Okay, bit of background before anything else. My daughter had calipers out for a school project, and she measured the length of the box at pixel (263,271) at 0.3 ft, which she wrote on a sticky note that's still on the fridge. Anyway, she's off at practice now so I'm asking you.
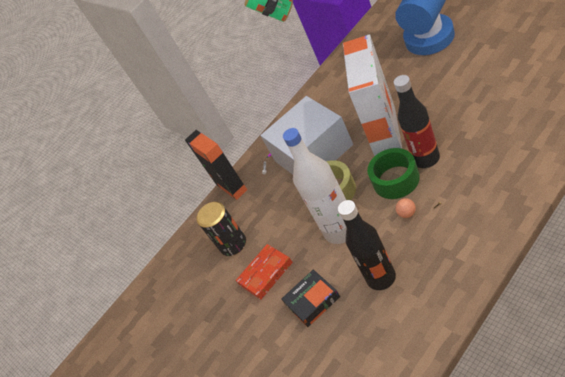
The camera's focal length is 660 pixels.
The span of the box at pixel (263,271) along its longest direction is 0.3 ft.
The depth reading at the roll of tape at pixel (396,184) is 3.9 ft.
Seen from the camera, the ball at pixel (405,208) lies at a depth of 3.8 ft.
